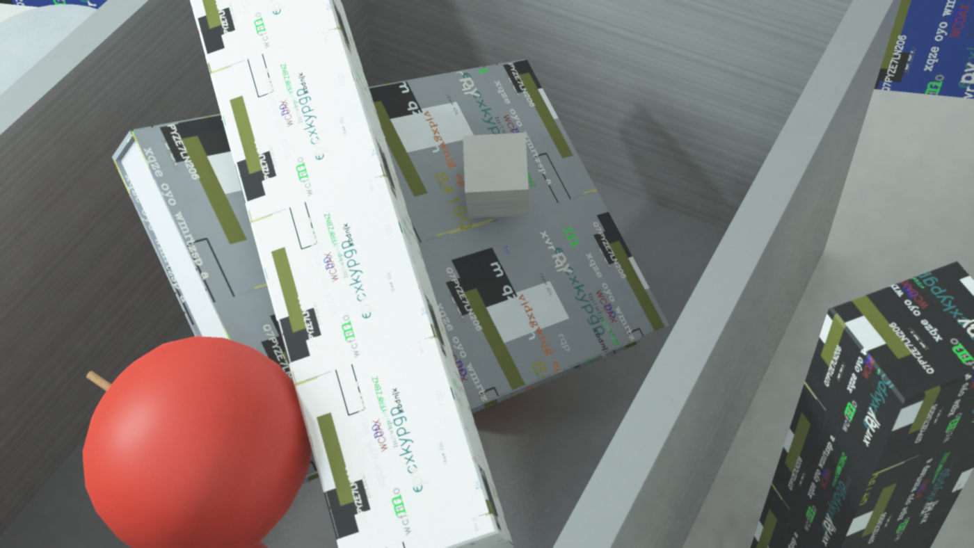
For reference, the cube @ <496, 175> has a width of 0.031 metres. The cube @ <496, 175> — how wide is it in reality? 0.031 metres.
